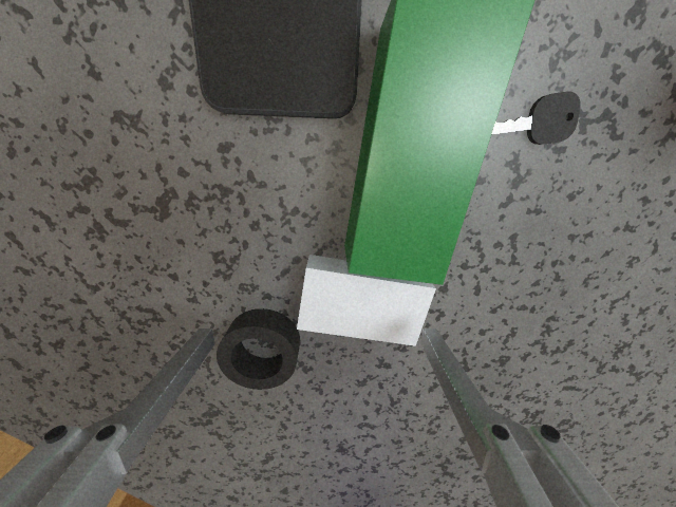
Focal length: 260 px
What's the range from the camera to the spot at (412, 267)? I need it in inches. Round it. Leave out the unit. 5
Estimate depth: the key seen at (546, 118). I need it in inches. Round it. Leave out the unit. 5
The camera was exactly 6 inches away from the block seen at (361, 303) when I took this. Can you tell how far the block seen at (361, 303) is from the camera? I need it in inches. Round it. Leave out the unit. 6
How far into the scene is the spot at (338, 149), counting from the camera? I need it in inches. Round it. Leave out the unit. 6
